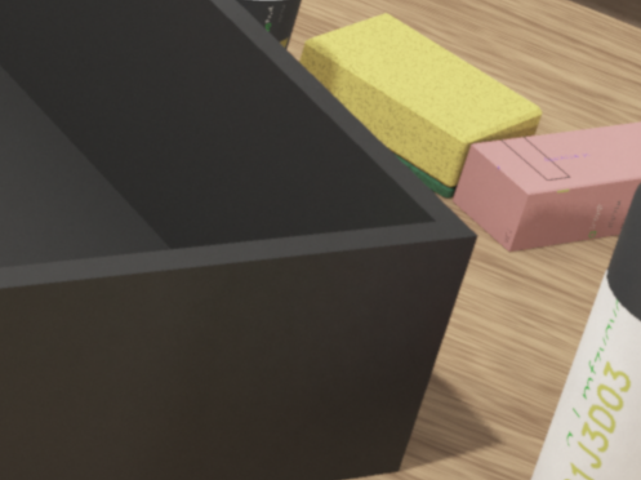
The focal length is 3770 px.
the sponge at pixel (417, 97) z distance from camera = 1.83 m.
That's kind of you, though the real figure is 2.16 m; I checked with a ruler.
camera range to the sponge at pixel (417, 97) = 2.16 m.
